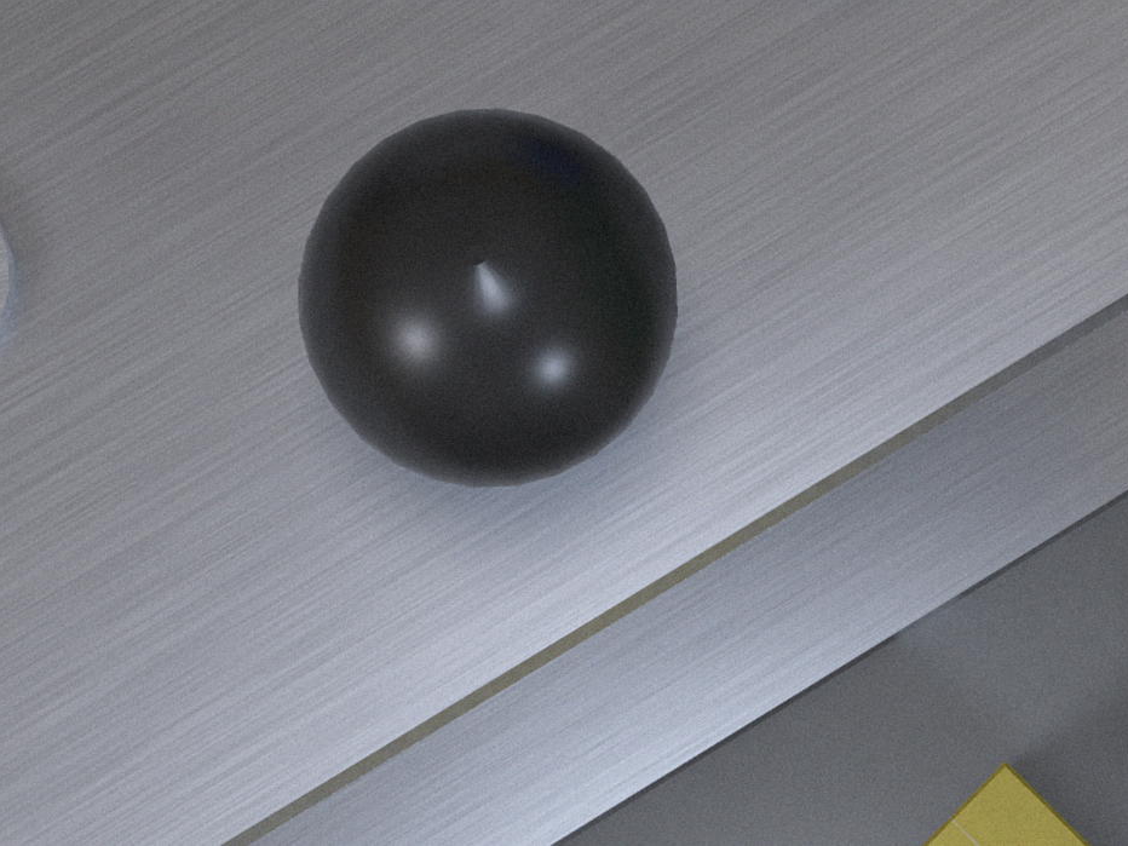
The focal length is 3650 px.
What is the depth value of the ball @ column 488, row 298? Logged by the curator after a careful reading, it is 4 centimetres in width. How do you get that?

True size ≈ 4.0 cm, as given
Endpoints: (299, 298), (675, 298)
Size in the image = 675 - 299 = 376 px
Depth = focal length · true size / size in the image = 3650 · 4.0 / 376 = 38.8 cm
